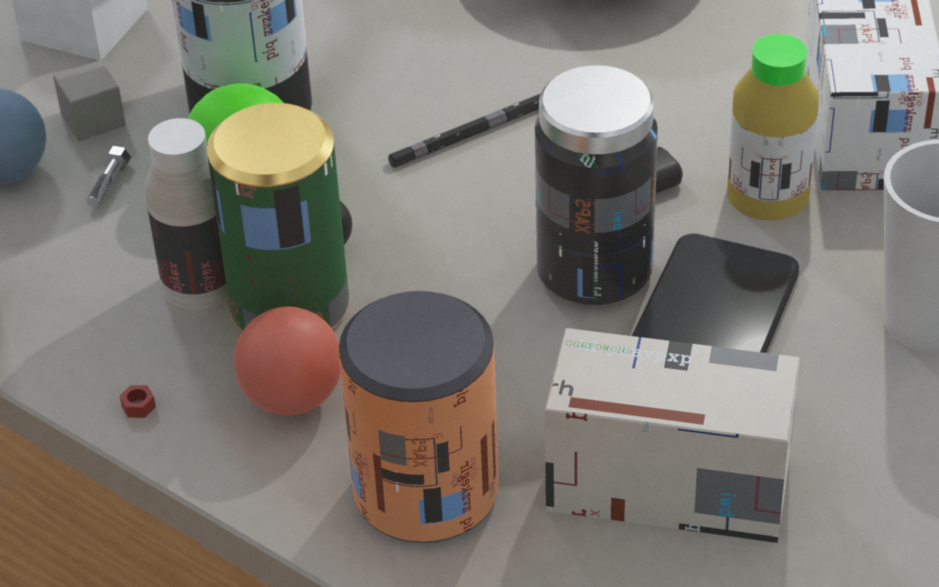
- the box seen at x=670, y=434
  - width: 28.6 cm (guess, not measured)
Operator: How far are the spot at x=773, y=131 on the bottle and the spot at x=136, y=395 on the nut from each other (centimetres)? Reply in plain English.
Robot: 37.8 cm
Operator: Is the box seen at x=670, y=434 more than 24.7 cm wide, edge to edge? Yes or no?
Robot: No
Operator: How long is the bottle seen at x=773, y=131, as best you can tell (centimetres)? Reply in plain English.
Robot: Around 11.1 cm, longest side.
